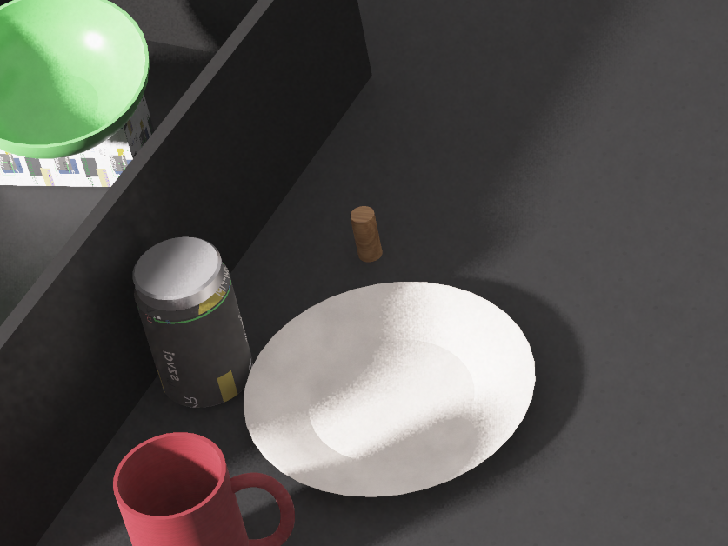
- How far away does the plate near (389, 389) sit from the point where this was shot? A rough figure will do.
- About 1.7 m.
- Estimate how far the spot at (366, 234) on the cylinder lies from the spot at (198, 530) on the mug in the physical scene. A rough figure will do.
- About 0.4 m.
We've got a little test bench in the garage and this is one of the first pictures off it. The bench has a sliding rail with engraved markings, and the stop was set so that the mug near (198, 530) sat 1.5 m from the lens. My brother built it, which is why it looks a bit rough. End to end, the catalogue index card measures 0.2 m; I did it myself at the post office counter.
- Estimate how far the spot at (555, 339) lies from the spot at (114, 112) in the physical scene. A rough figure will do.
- About 0.4 m.
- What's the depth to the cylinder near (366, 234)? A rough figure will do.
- About 1.8 m.
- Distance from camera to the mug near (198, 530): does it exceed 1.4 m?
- Yes.
